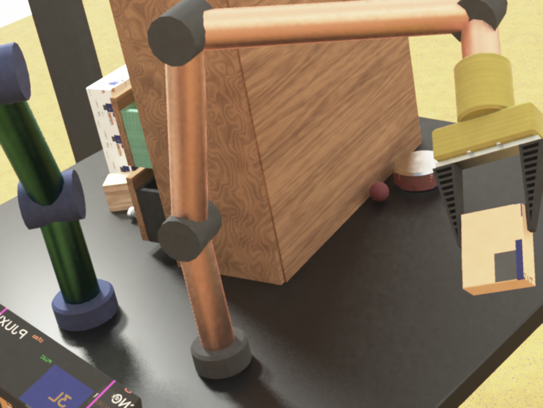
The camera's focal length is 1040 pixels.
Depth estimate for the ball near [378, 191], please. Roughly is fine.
160 cm
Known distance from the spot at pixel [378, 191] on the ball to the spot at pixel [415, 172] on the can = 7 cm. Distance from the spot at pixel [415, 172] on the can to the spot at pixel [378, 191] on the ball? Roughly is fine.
7 cm
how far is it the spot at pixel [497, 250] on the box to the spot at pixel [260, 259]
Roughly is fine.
51 cm
